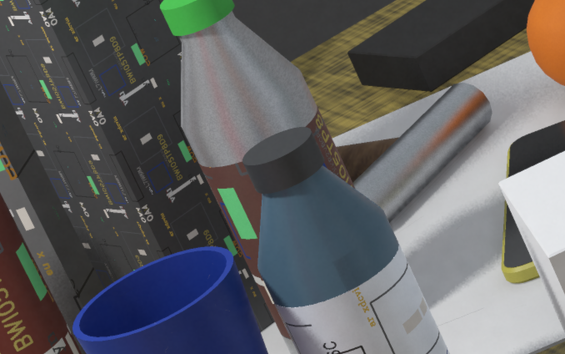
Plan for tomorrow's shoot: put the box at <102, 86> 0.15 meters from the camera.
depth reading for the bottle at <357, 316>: 1.24 meters
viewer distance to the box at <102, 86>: 1.41 meters
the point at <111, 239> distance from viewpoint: 1.47 meters
